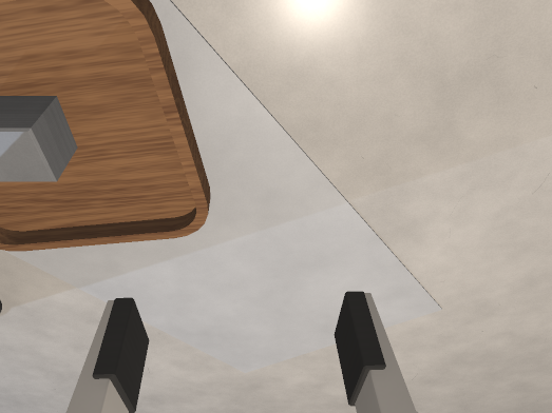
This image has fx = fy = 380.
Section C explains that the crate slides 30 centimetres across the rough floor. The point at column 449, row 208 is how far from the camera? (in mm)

Its depth is about 240 millimeters.

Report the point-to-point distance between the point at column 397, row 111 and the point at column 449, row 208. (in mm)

About 84 millimeters, straight-line.

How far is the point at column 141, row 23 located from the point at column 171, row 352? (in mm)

324 millimeters or so.

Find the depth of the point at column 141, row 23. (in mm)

The point at column 141, row 23 sits about 140 millimeters away.

